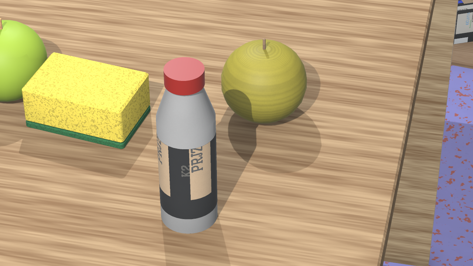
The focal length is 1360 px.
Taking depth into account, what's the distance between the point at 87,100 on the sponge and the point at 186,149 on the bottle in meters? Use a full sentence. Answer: A straight line from the point at 87,100 on the sponge to the point at 186,149 on the bottle would be 0.15 meters long.
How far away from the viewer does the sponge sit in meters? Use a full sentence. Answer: The depth of the sponge is 1.13 meters.
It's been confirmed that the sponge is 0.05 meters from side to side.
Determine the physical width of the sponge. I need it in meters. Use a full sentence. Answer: In reality, the sponge is 0.05 meters wide.
